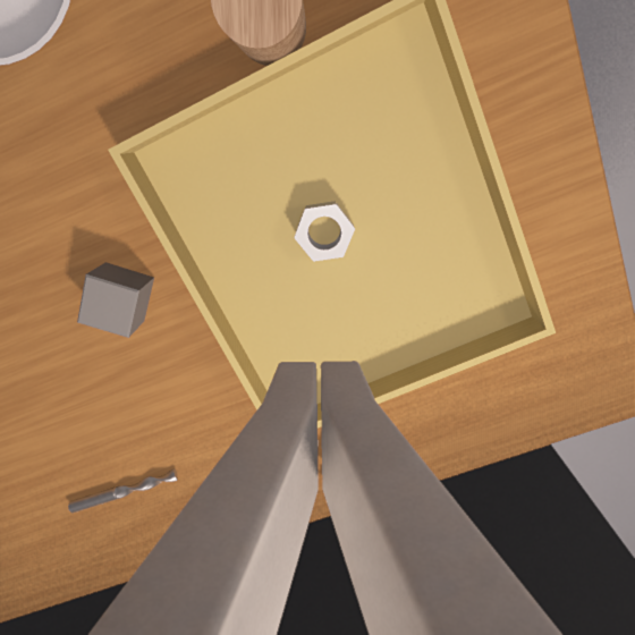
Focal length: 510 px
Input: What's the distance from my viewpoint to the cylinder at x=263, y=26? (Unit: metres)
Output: 0.23 m
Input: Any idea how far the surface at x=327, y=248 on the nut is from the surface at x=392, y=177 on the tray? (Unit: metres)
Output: 0.059 m
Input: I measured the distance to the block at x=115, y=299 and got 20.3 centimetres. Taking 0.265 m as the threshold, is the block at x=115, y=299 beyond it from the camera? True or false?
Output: False
